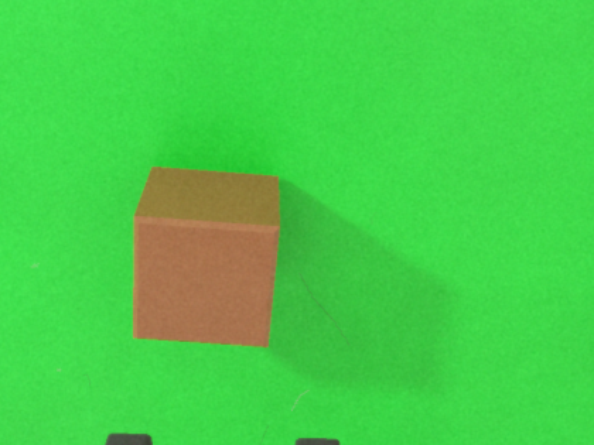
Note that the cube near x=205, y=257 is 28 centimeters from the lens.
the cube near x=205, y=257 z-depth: 28 centimeters
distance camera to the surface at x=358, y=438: 38.2 centimeters
